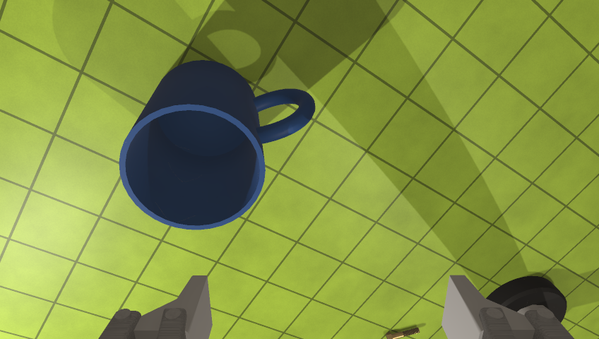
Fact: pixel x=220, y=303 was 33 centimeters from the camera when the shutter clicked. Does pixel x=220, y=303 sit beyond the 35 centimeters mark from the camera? No
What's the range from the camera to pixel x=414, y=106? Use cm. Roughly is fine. Approximately 27 centimeters
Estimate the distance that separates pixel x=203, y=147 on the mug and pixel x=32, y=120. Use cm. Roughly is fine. Approximately 10 centimeters
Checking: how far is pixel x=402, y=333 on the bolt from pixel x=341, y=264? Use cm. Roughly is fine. Approximately 11 centimeters
